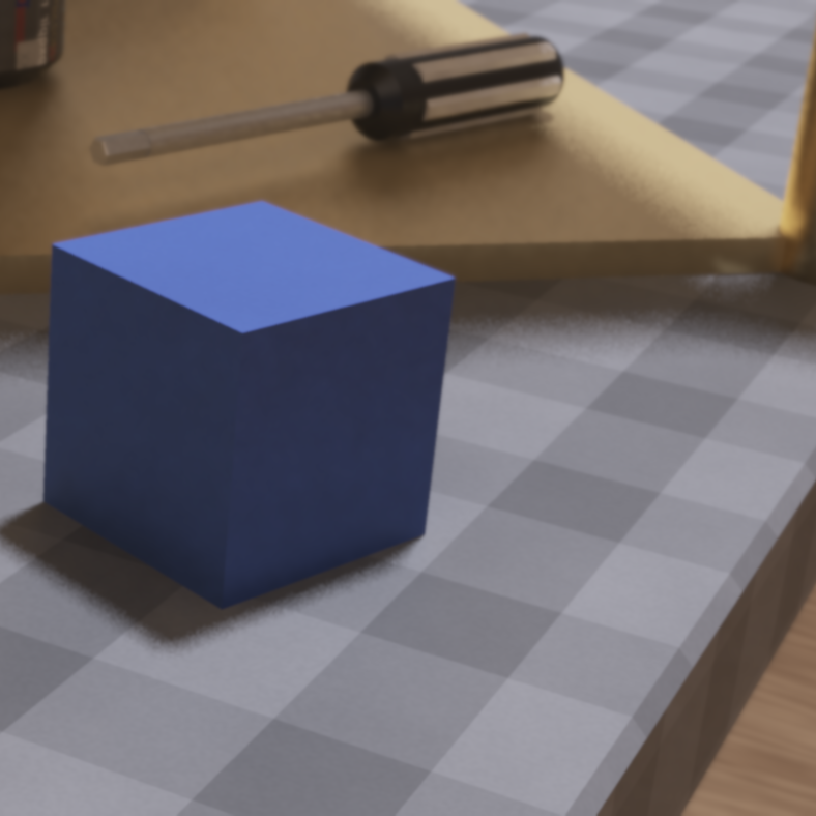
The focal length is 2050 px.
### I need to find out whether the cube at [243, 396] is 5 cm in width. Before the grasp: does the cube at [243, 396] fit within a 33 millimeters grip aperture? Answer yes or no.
no

